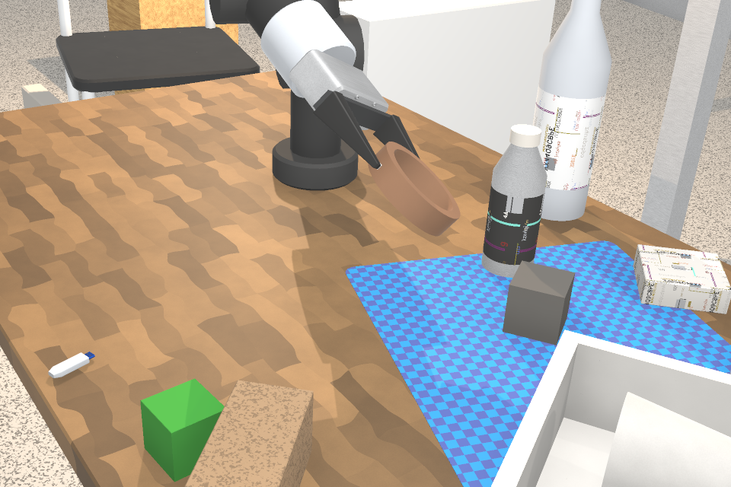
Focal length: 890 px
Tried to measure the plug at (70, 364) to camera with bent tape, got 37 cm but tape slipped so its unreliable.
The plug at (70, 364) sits 74 cm from the camera.
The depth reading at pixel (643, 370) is 67 cm.
